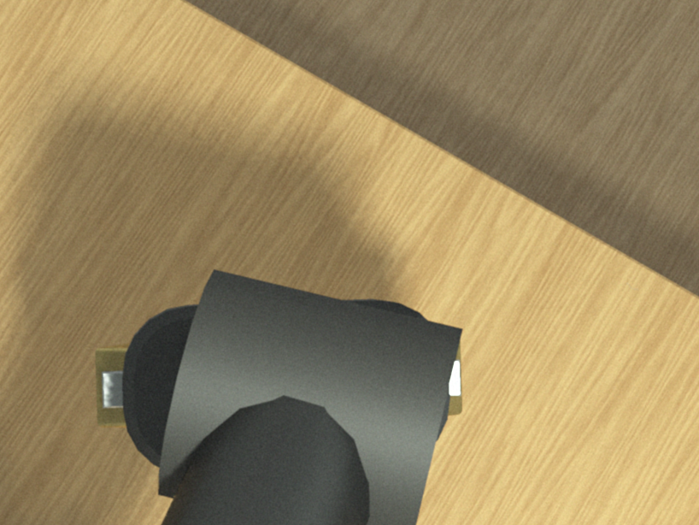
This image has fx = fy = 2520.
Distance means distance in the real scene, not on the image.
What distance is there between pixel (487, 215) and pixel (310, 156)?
9.6 cm
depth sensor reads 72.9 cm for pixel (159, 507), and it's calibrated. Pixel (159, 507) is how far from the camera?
72.9 cm
